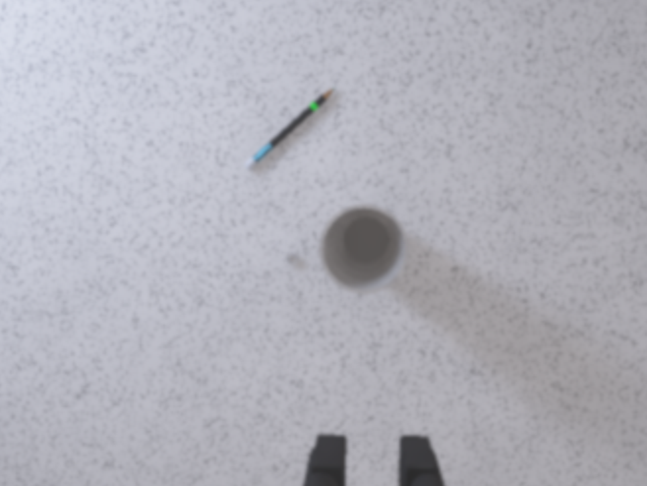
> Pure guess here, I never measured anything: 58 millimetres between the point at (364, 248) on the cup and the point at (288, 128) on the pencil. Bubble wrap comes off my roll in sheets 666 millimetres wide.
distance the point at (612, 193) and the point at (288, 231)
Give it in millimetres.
293 millimeters
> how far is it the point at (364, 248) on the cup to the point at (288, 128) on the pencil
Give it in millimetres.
126 millimeters
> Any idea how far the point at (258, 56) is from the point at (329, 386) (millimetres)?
306 millimeters
